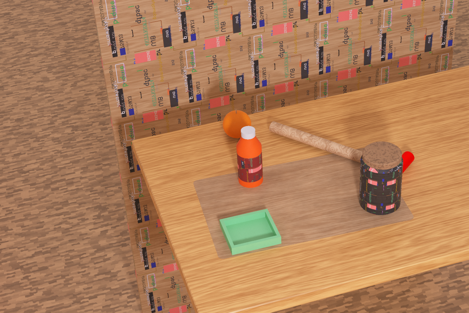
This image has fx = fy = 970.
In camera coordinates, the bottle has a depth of 203 centimetres.
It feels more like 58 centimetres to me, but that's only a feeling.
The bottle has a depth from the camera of 203 centimetres.
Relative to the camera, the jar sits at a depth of 192 centimetres.
